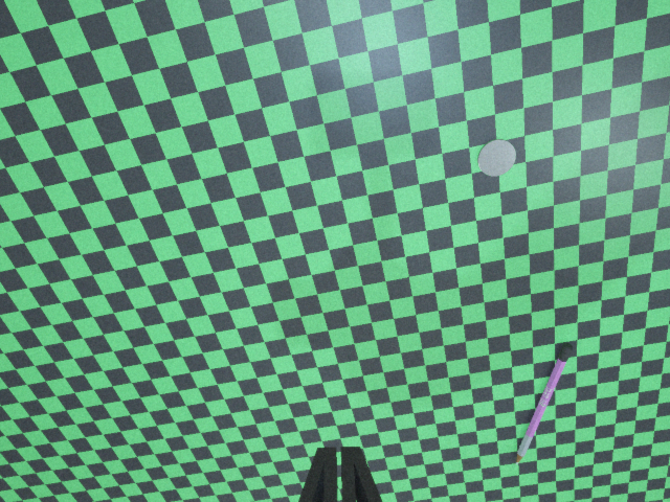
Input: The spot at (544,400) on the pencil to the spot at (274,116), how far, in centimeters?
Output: 32.3
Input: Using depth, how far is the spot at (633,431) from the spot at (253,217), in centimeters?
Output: 39.6
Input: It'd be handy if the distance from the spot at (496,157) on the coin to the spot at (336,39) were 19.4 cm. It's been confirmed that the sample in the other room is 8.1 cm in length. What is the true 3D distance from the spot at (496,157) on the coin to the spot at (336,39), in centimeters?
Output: 12.6
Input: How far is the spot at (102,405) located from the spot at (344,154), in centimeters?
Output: 31.3
